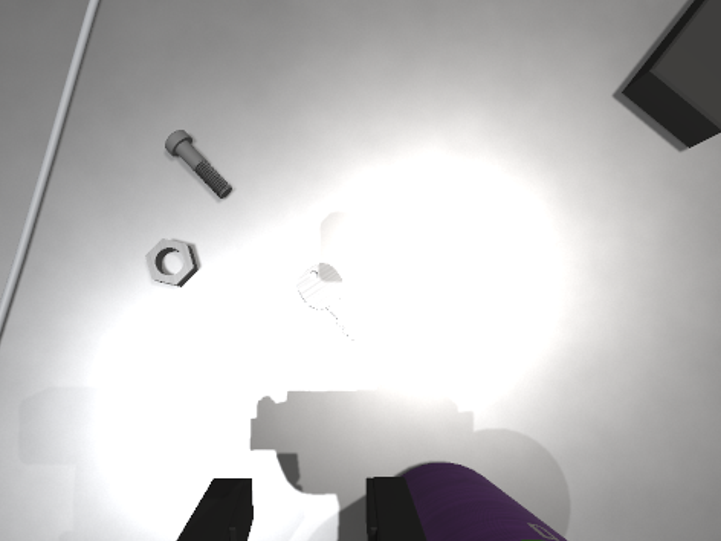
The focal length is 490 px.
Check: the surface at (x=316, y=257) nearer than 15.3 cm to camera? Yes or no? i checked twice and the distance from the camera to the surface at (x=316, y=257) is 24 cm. no
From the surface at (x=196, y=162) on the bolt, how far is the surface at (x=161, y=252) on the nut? around 4.5 cm
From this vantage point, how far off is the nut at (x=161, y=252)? around 22.4 cm
